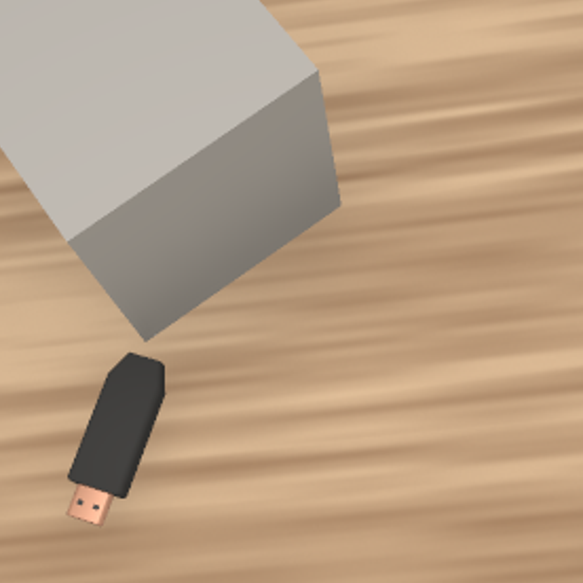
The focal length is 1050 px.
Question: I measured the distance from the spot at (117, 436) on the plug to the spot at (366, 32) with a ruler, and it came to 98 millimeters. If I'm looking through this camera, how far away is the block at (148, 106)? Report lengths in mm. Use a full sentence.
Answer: The distance from the camera to the block at (148, 106) is 168 millimeters.

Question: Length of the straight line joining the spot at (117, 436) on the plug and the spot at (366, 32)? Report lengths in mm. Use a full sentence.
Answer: The direct distance between the spot at (117, 436) on the plug and the spot at (366, 32) works out to 98 millimeters.

